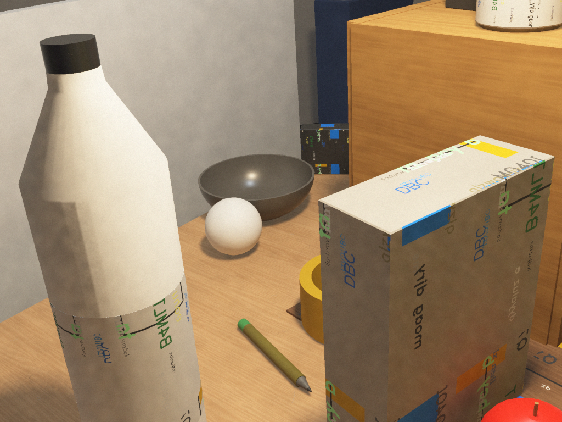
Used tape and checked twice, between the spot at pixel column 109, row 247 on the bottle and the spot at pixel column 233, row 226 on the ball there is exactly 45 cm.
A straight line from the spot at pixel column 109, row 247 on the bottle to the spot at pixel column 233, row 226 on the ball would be 45 cm long.
